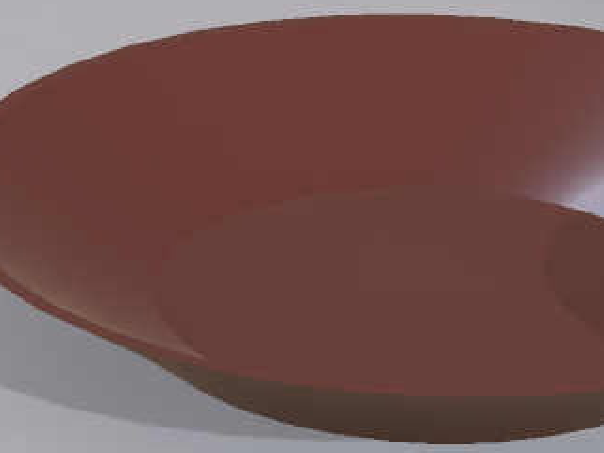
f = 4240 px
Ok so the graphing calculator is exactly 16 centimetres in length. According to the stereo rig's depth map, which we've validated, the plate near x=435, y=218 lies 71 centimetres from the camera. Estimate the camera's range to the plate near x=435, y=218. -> 71 centimetres.
